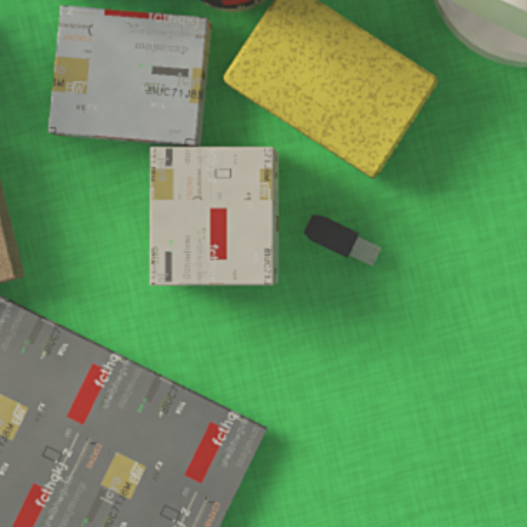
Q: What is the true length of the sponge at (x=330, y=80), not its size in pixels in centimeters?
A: 10.1 centimeters.
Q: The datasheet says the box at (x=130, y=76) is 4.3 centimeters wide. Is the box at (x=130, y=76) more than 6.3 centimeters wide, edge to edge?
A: No.
